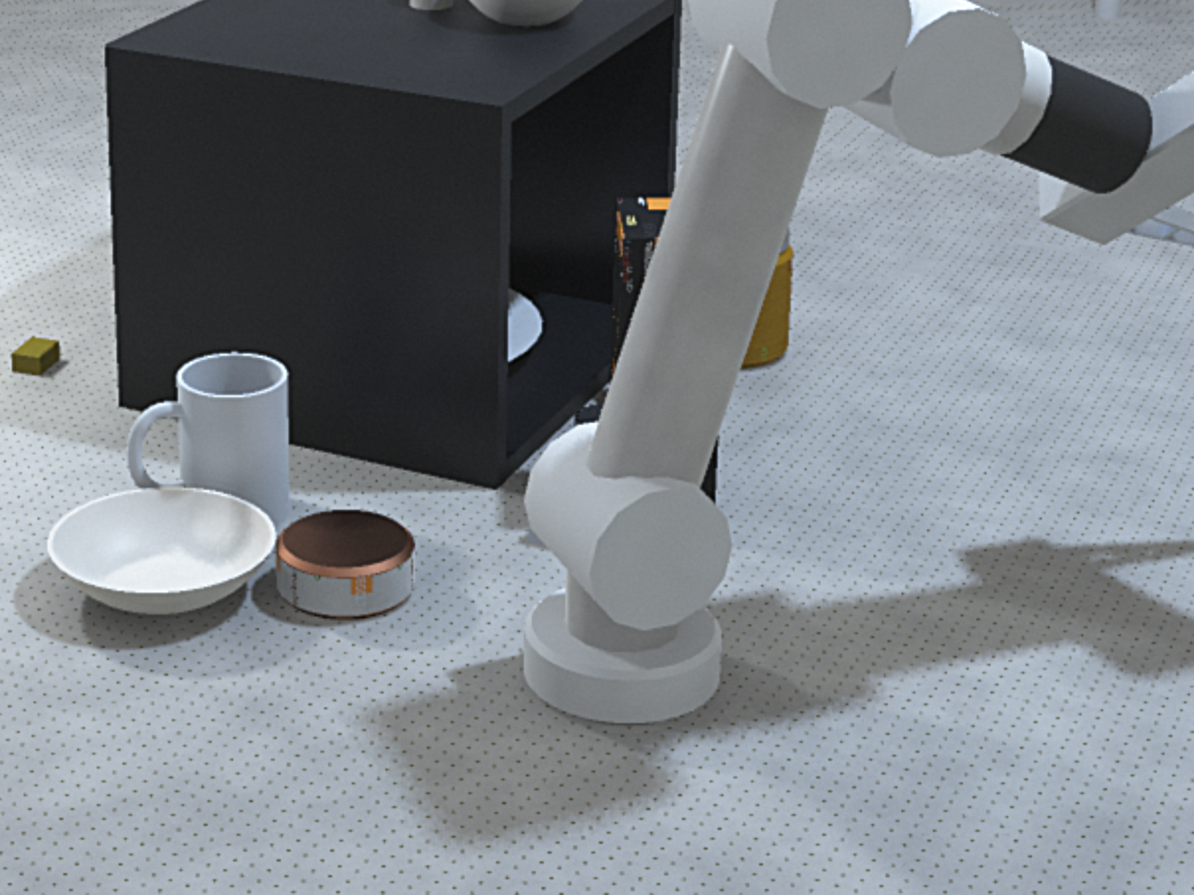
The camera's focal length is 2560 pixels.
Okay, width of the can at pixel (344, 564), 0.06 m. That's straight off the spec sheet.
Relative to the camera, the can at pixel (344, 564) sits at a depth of 1.12 m.
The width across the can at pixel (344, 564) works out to 0.06 m.
